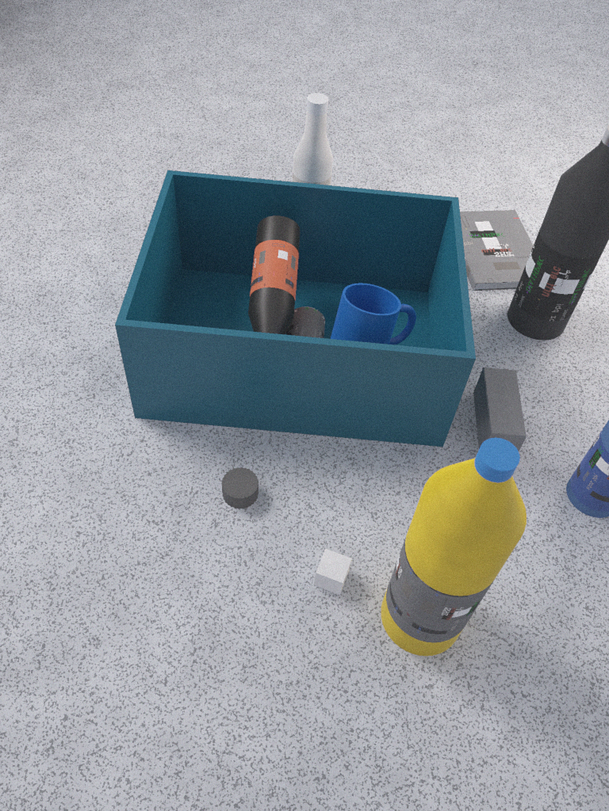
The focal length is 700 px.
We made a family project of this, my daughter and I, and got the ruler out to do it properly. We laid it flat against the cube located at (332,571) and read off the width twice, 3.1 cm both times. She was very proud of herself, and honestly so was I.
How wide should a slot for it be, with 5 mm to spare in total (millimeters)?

36

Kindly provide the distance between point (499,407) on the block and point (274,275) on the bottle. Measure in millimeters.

328

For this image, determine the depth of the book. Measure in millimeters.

1129

